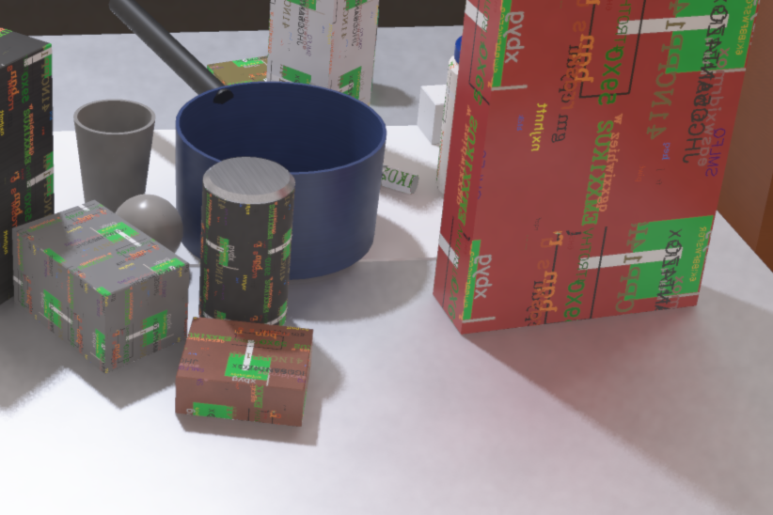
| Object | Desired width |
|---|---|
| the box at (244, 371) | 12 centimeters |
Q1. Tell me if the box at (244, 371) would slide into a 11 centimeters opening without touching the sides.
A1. yes

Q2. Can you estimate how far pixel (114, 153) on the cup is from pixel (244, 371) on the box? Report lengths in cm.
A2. around 25 centimeters

